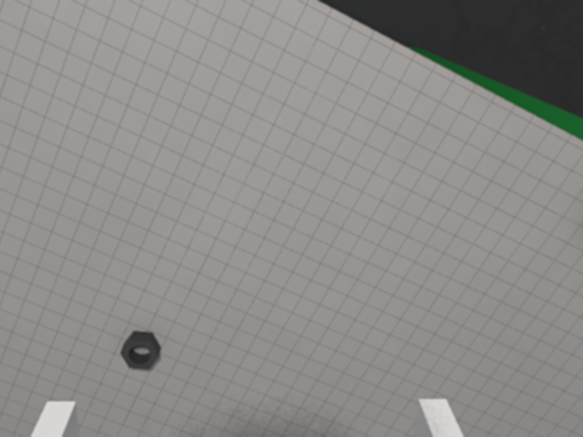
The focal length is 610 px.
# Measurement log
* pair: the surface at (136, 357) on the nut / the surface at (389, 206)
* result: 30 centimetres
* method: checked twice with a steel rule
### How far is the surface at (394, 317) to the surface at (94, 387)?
32.8 centimetres

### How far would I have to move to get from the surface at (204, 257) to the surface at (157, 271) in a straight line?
5 centimetres

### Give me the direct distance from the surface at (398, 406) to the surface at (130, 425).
29.7 centimetres

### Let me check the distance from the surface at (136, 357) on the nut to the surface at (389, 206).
30 centimetres

